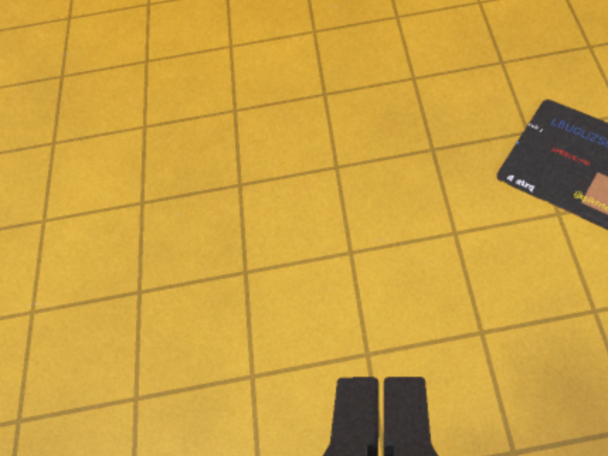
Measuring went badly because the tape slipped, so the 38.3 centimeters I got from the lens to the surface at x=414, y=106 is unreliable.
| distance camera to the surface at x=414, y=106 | 29.3 centimeters |
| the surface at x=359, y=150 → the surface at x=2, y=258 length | 16.9 centimeters |
